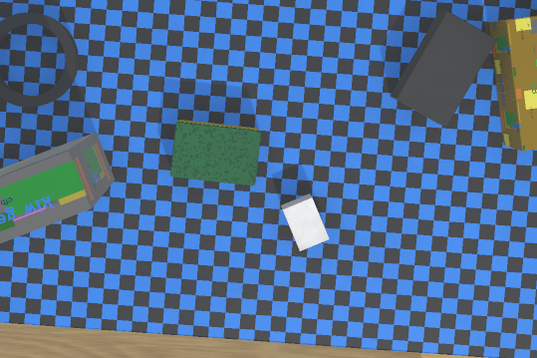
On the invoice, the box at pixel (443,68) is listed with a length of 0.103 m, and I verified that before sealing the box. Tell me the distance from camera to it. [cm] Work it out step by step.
Physical size = 10.3 cm (given)
Edges: (418, 112), (468, 24)
Apparent size = √((468 - 418)² + (112 - 24)²) = 101 px
Focal length ≈ 1060 px
Depth = focal length · physical size / apparent size = 1060 · 10.3 / 101 = 108.1 cm
